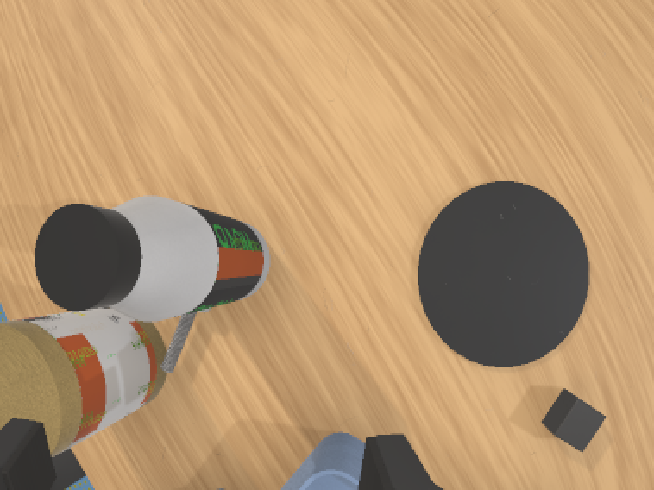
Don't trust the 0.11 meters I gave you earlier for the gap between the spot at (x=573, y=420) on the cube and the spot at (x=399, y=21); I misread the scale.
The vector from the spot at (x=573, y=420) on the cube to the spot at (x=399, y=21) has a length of 0.24 meters.
